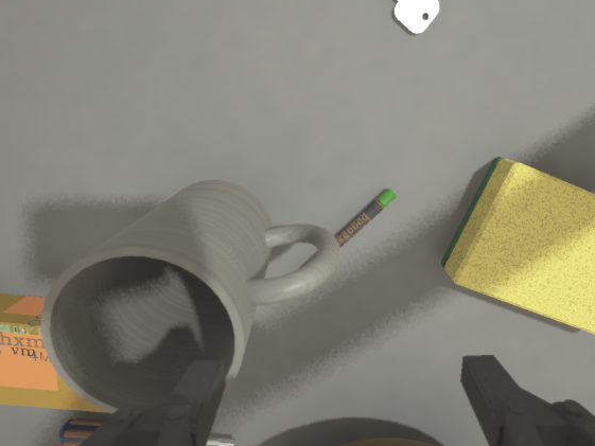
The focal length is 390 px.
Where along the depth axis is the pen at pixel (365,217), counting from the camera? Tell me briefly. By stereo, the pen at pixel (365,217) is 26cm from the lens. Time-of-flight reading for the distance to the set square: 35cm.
That's 26cm.
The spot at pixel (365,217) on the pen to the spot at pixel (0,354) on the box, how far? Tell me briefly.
I get 25.6cm.
